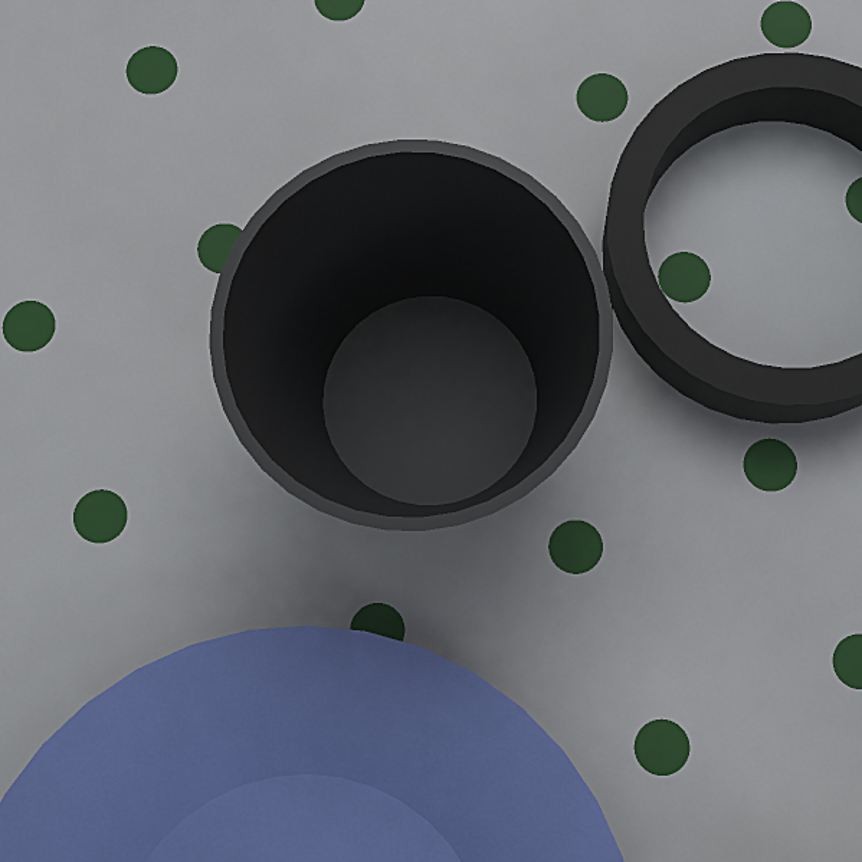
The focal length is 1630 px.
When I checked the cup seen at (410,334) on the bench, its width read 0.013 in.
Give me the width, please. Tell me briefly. 0.013 in can't be right. It looks like about 3.5 in.
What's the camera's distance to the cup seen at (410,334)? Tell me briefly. It's roughly 17.1 in from the lens.
